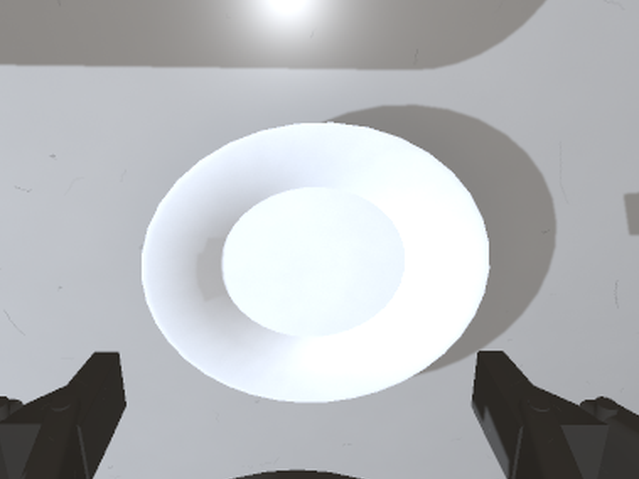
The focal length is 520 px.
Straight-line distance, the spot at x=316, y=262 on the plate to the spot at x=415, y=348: 66 millimetres.
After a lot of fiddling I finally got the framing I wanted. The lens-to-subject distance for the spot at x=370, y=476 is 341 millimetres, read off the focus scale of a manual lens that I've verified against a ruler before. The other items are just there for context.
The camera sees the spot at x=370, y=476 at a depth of 341 millimetres.
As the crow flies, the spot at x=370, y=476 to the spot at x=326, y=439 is 46 millimetres.
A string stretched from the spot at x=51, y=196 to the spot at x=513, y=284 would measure 218 millimetres.
